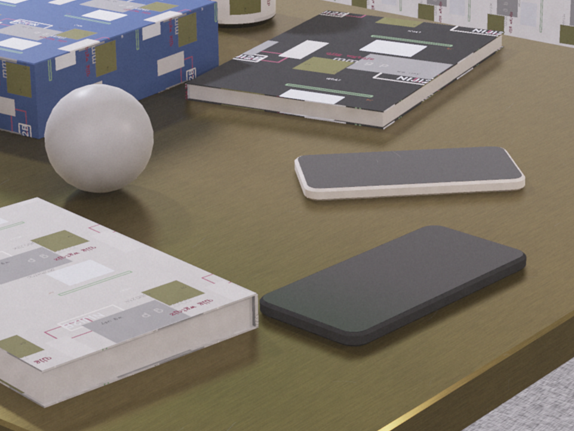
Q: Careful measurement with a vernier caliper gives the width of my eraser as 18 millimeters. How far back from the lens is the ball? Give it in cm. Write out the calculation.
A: Real size ≈ 6.9 cm
Edges: (60, 100), (137, 176)
Apparent size = √((137 - 60)² + (176 - 100)²) = 108 px
Focal length ≈ 1830 px
Distance from the camera = focal length × real size / apparent size = 1830 × 6.9 / 108 = 116.9 cm
